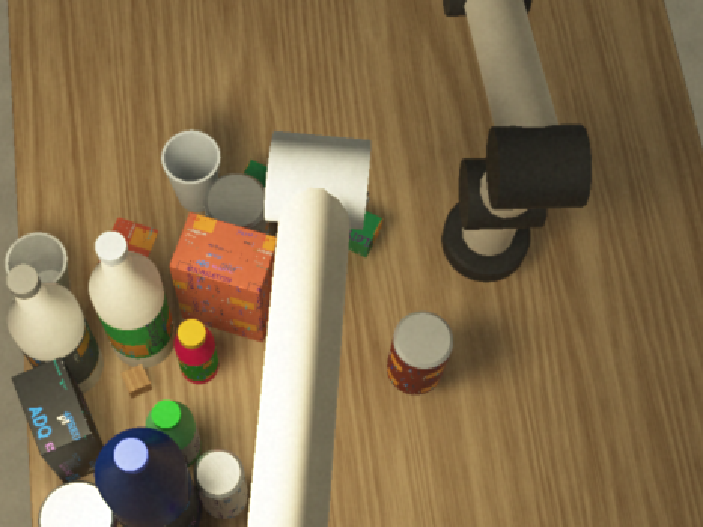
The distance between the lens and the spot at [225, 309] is 147.8 centimeters.
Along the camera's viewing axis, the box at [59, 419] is 135.6 centimeters out.
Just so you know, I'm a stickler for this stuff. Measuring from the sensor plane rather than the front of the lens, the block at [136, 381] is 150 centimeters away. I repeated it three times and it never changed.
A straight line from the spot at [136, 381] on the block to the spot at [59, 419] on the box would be 16.2 centimeters long.
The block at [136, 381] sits 150 centimeters from the camera.
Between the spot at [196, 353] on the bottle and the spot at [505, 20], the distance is 48.5 centimeters.
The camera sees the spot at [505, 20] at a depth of 132.1 centimeters.
